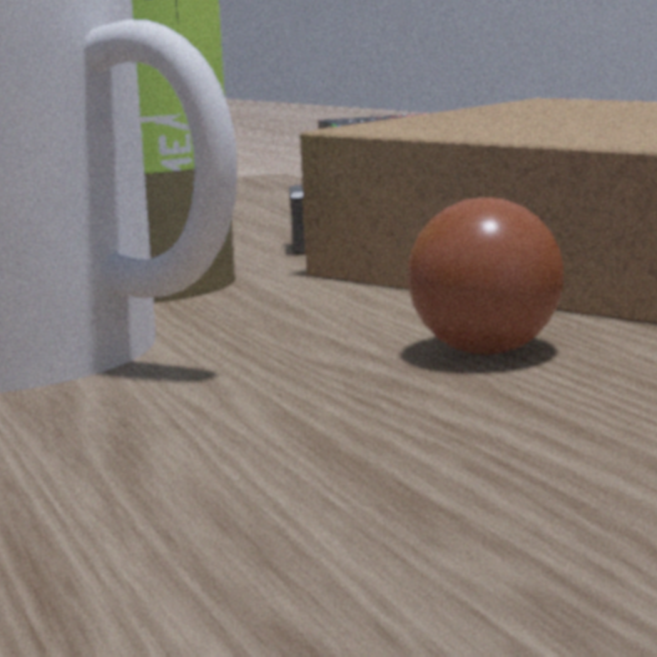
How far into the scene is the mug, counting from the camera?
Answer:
Approximately 31.5 centimeters
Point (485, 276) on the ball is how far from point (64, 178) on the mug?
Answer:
Approximately 10.3 centimeters
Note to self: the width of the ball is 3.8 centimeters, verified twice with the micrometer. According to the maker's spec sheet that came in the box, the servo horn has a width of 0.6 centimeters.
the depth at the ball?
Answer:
Approximately 31.6 centimeters
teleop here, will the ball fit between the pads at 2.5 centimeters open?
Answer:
No
